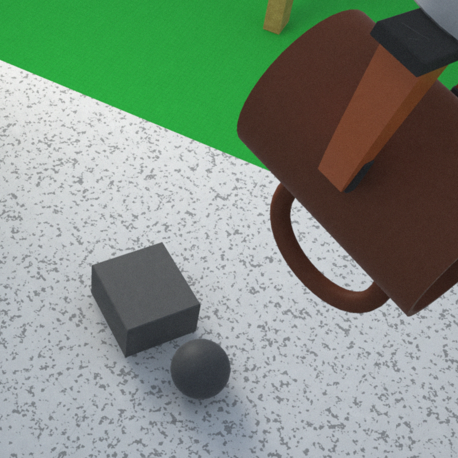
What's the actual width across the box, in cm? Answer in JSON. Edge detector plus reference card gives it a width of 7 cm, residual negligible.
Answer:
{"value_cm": 7}
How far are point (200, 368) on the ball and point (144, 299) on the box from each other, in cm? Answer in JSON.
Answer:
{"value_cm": 7}
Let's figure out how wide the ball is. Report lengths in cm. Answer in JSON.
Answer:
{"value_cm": 4}
